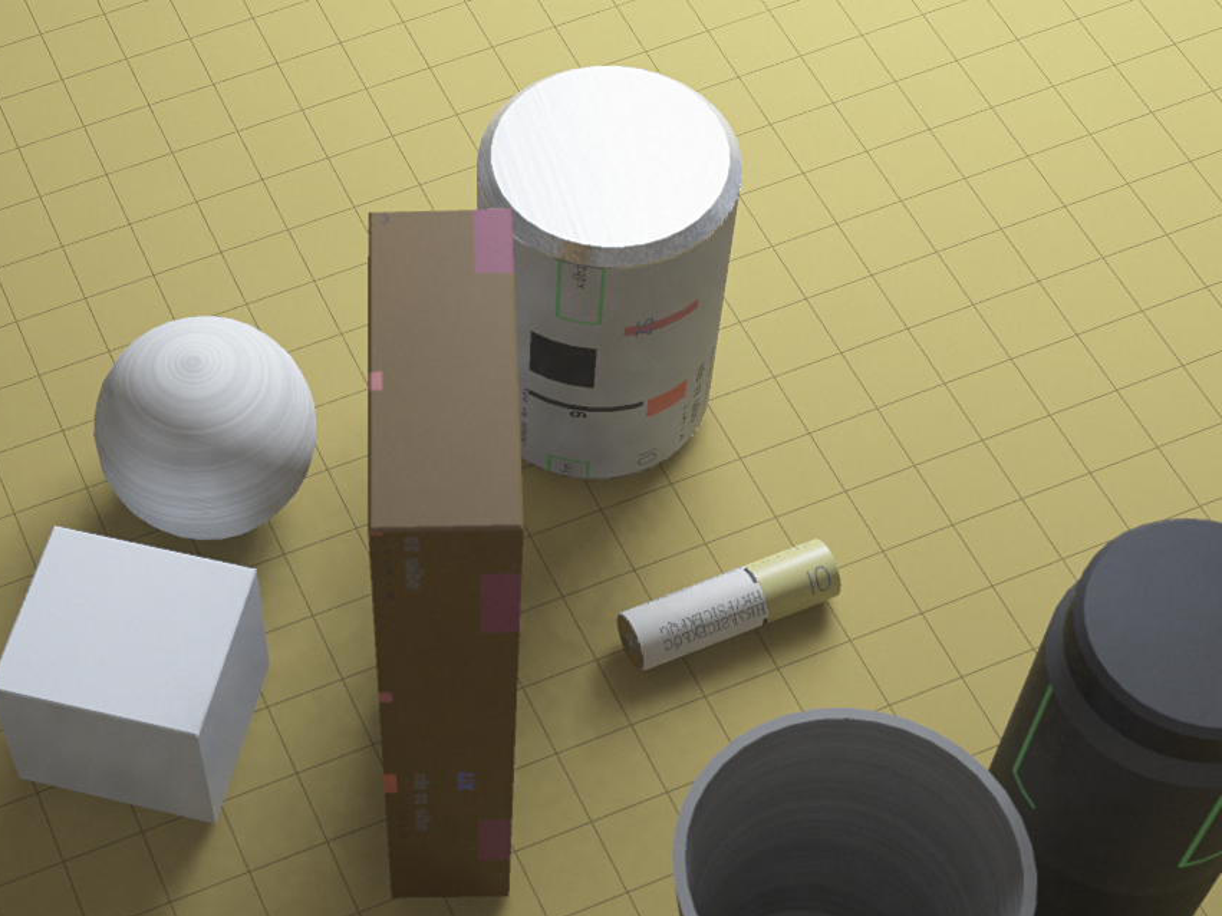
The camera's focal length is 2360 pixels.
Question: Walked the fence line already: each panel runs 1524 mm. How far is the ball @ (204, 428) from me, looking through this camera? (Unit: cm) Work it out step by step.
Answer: Real size ≈ 6.5 cm
Edge pixels: (94, 427), (315, 427)
Apparent size = 315 - 94 = 221 px
Depth = focal length × real size / apparent size = 2360 × 6.5 / 221 = 69.4 cm
